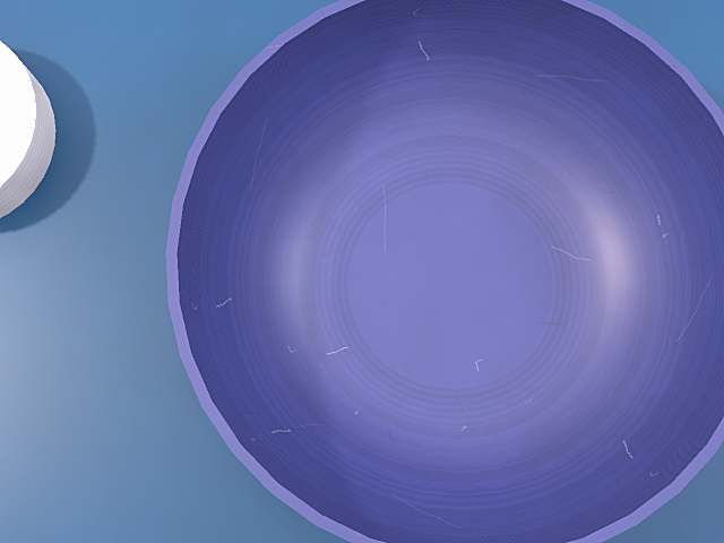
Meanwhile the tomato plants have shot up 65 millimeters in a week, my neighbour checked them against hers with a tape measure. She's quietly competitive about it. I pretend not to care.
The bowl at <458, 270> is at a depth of 290 millimeters.
